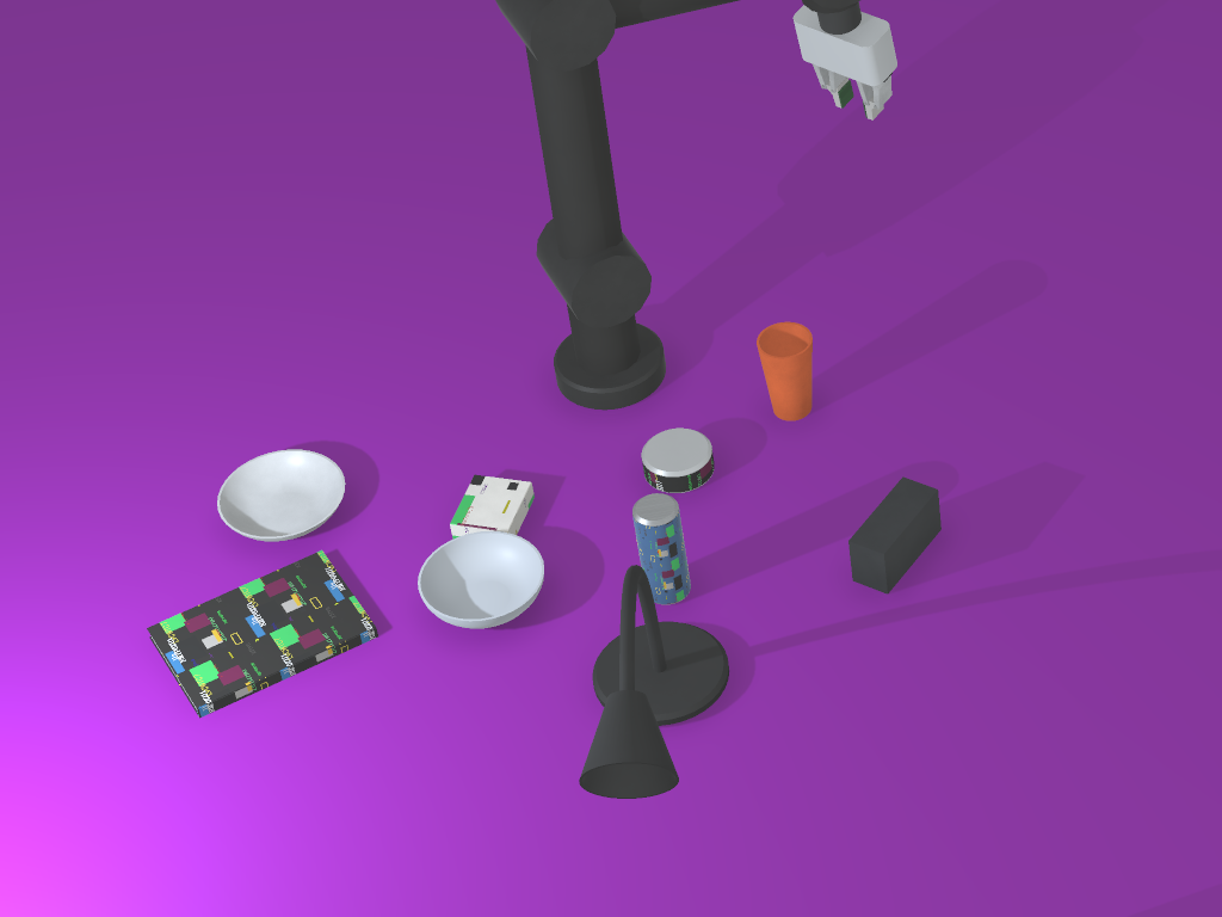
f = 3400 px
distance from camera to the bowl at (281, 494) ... 4.13m
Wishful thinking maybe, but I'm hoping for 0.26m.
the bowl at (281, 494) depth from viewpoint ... 4.13m
